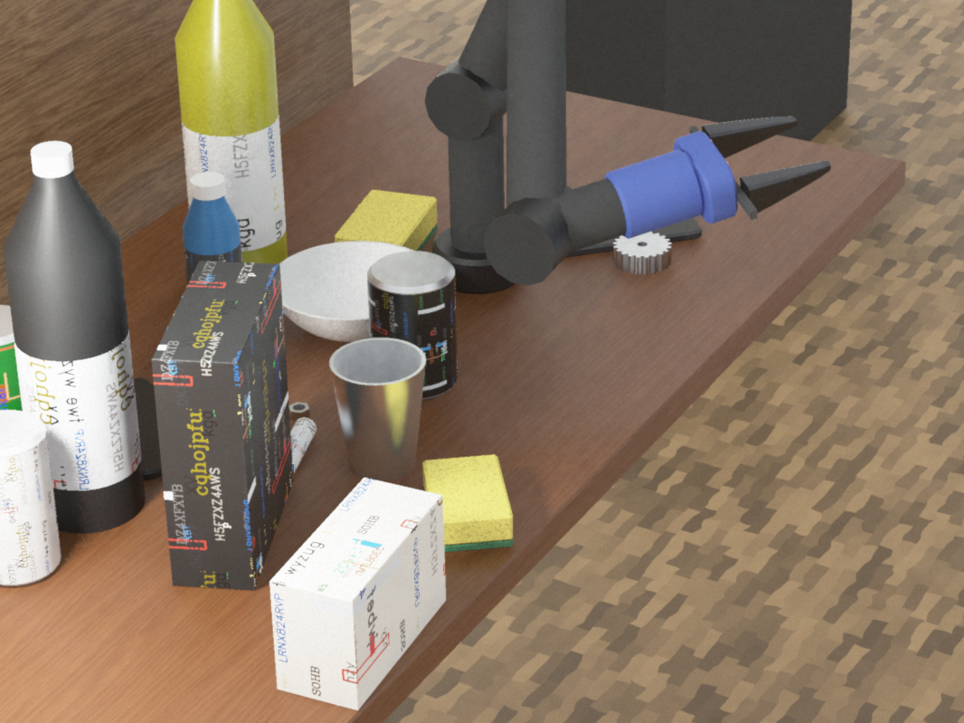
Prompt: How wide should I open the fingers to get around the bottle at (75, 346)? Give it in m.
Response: 0.09 m.

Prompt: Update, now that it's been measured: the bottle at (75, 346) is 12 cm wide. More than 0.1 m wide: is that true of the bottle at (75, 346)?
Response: Yep.

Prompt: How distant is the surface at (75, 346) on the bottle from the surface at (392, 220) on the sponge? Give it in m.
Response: 0.75 m.

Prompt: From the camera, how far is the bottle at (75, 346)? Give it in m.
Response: 2.72 m.

